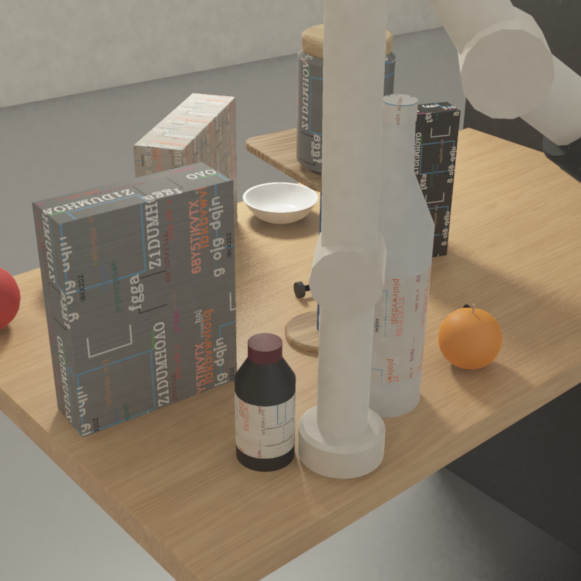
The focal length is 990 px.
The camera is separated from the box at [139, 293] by 0.881 meters.
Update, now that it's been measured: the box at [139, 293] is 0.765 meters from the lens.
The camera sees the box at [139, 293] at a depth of 0.765 meters.
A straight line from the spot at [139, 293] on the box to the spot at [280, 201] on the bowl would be 0.451 meters long.
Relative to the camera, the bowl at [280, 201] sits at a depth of 1.19 meters.
